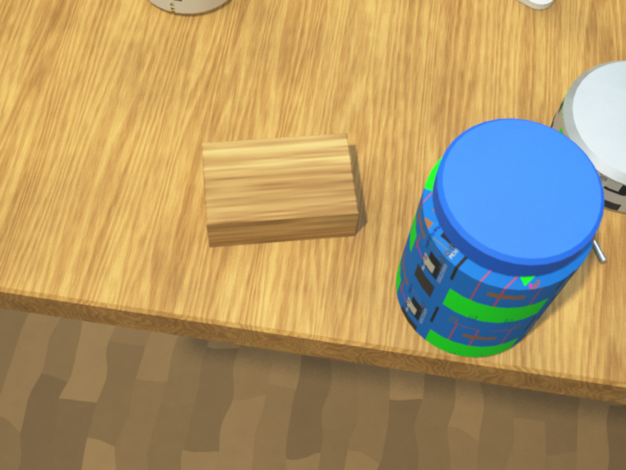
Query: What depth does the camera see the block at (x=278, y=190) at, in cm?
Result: Somewhere near 44.5 cm.
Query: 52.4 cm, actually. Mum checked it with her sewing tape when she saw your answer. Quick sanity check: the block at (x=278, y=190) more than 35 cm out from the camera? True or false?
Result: True.
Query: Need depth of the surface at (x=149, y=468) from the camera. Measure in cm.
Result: The depth is 153.7 cm.
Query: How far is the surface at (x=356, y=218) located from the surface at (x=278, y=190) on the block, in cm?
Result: Straight line: 5.1 cm.
